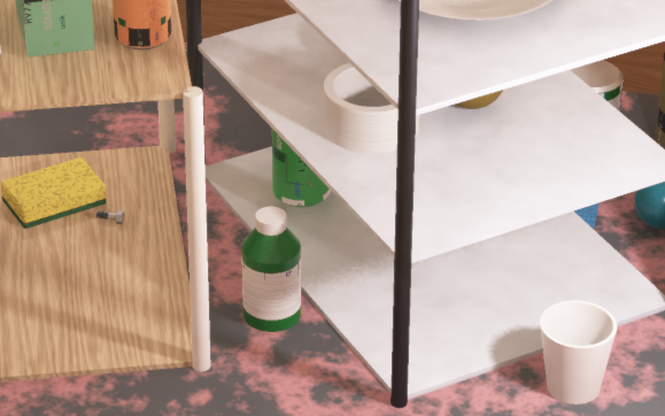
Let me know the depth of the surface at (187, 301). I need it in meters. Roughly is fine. 2.4
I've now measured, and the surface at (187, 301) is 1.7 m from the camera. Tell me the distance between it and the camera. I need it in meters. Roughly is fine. 1.7
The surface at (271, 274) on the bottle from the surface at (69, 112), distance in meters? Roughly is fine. 0.3
